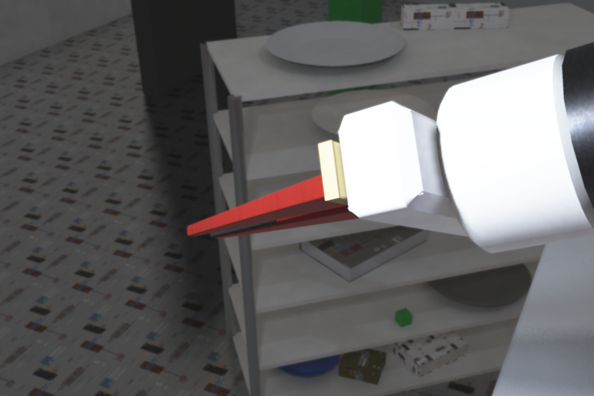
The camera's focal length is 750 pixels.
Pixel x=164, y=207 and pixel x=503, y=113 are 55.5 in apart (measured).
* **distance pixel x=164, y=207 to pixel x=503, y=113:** 55.5 in
